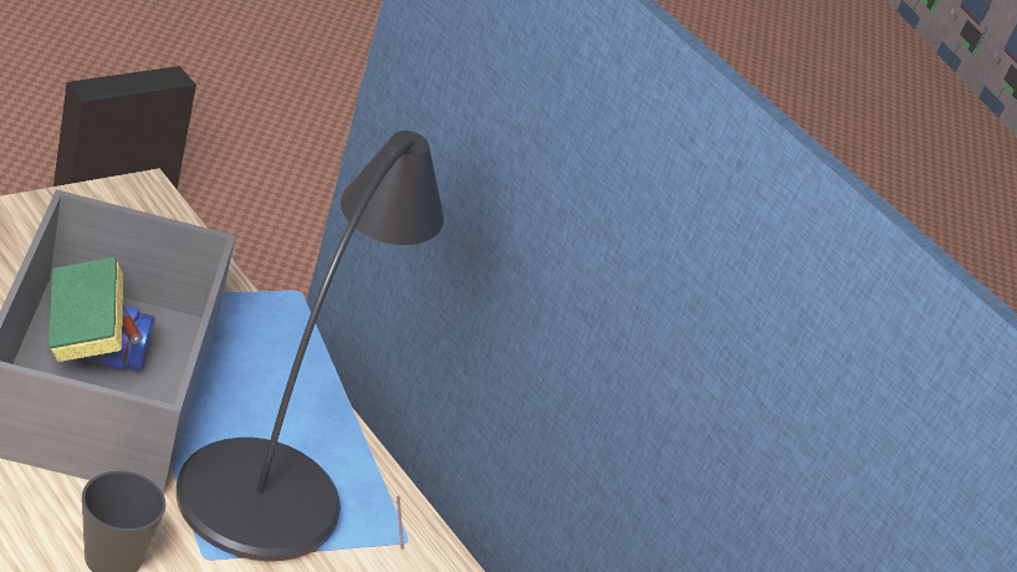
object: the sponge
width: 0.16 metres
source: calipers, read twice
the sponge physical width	0.16 metres
